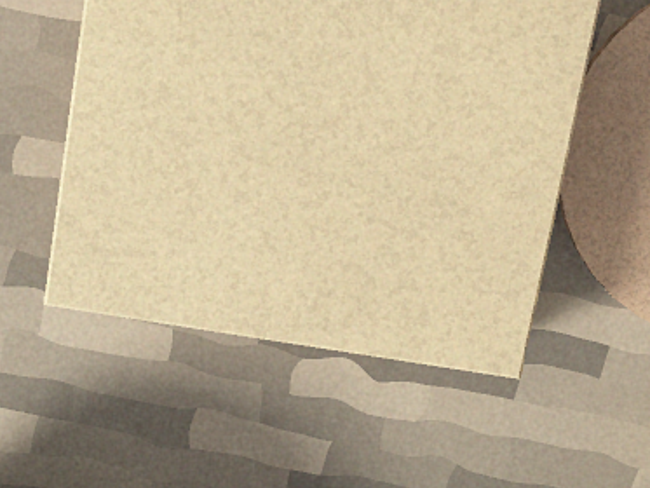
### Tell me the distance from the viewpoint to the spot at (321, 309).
about 30.6 centimeters

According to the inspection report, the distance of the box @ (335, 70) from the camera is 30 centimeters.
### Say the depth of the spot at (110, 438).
about 34.5 centimeters

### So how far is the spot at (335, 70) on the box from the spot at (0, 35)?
about 8.7 centimeters

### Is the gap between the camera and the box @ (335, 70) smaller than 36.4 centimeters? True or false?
true

